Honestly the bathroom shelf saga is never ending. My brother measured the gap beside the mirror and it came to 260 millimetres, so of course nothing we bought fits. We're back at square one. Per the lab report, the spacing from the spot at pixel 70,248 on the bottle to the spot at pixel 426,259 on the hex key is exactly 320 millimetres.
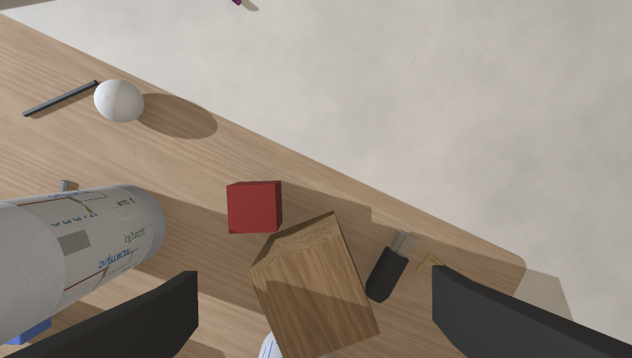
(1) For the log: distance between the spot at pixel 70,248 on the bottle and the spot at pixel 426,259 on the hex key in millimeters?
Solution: 320
